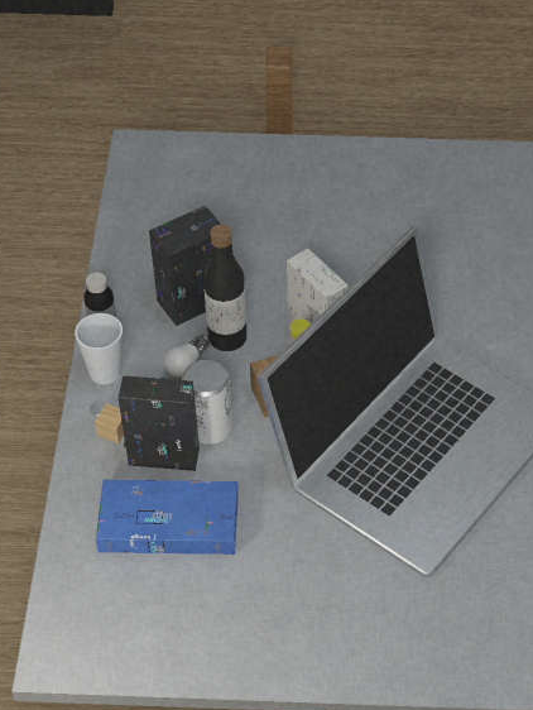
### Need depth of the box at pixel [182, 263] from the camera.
2.3 m.

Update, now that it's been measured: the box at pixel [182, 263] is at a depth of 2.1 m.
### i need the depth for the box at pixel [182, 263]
2.1 m.

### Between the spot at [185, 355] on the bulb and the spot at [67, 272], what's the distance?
1.1 m.

